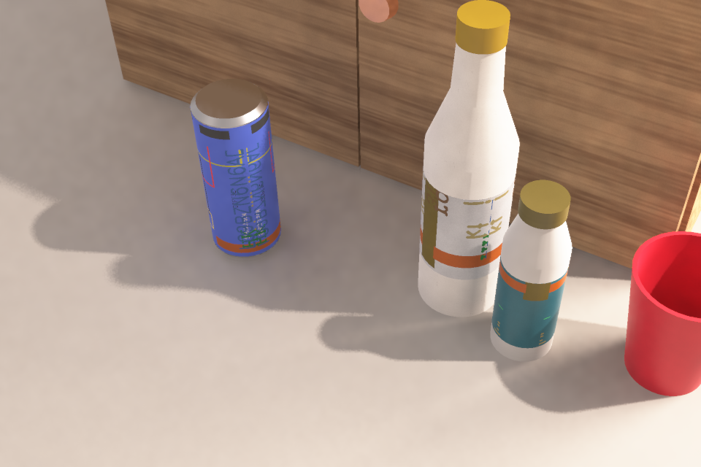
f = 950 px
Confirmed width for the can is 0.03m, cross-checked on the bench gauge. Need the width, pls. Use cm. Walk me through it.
Physical size = 3.0 cm, as given
No estimate is needed, so the answer is 3.0 cm.
